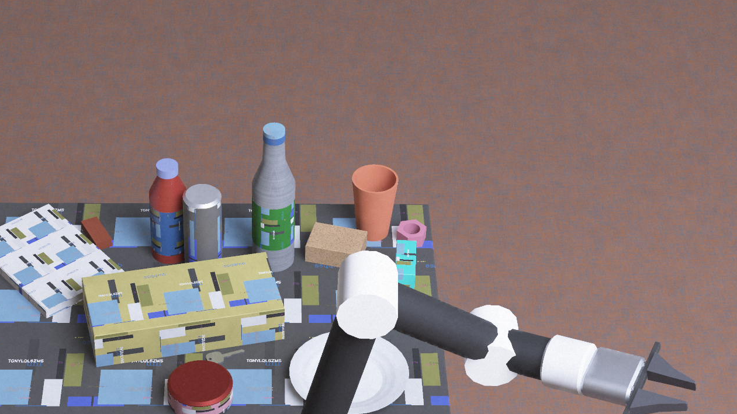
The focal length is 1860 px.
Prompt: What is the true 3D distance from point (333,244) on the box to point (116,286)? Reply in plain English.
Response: roughly 32 cm

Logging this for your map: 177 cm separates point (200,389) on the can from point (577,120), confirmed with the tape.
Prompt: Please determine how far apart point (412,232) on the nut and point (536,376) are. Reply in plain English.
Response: I get 68 cm.

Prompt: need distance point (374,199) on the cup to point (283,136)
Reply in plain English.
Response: Straight line: 19 cm.

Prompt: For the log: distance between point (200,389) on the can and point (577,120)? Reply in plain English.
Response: Using the given value, 177 cm.

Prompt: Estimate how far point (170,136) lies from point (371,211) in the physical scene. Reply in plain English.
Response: I get 131 cm.

